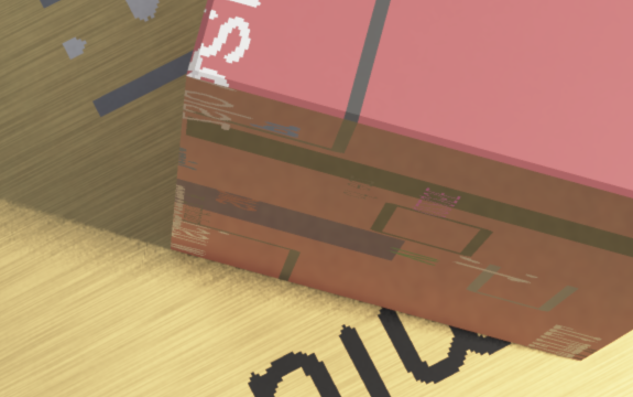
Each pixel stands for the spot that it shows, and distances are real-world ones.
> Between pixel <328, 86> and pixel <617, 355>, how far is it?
Roughly 19.8 cm
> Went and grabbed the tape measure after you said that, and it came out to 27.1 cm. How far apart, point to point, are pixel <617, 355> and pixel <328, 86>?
27.1 cm
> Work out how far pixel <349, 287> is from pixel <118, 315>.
Roughly 5.9 cm
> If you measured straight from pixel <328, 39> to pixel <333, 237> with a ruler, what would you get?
Roughly 15.4 cm
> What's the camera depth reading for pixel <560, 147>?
Roughly 54.6 cm
